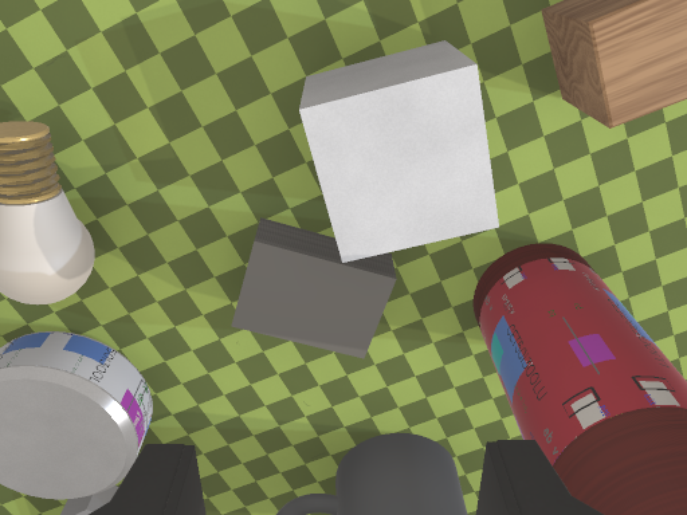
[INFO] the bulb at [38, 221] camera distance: 22.4 centimetres.
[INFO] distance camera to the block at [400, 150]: 18.9 centimetres.
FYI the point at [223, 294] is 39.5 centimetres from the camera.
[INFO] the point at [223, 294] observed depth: 39.5 centimetres.
